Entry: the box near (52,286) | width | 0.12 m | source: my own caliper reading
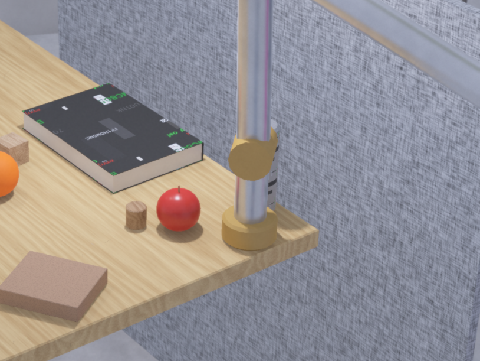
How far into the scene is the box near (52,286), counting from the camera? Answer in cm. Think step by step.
Actual span = 12.0 cm (your figure)
Edge pixels: (9, 275), (96, 296)
Apparent span = √((96 − 9)² + (296 − 275)²) = 89 px
Focal length ≈ 1450 px
Distance from the camera = focal length × actual span ÷ apparent span = 1450 × 12.0 ÷ 89 = 195.5 cm
